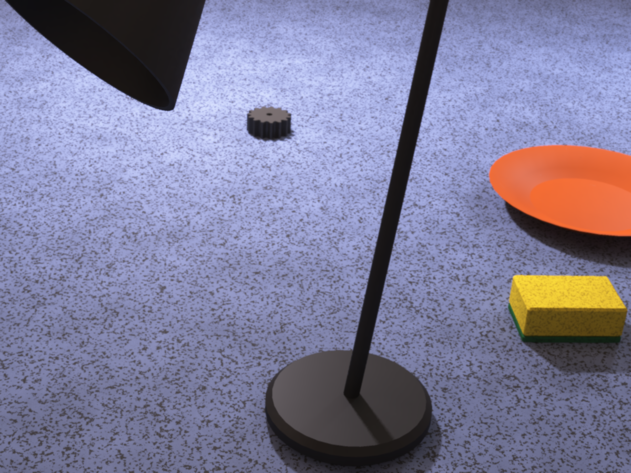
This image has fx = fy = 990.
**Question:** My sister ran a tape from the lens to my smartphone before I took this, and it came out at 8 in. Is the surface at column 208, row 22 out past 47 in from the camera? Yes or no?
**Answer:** yes

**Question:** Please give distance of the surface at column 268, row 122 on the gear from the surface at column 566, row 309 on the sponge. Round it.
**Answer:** About 19 in apart.

